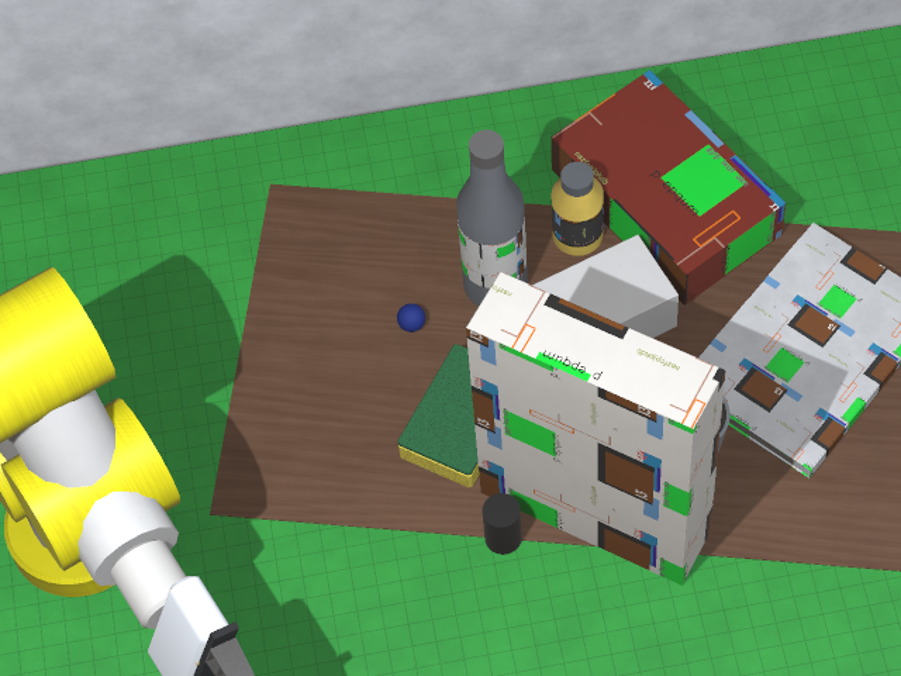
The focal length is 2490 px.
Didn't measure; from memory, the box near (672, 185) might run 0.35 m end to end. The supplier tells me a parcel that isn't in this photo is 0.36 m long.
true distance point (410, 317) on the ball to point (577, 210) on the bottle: 0.18 m
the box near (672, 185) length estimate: 0.21 m
